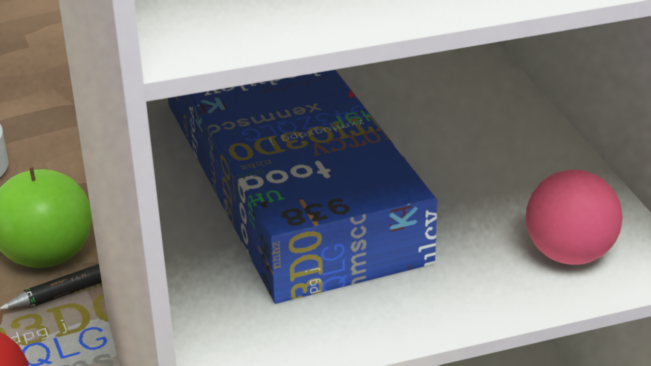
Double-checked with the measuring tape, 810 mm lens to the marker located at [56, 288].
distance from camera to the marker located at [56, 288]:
810 mm
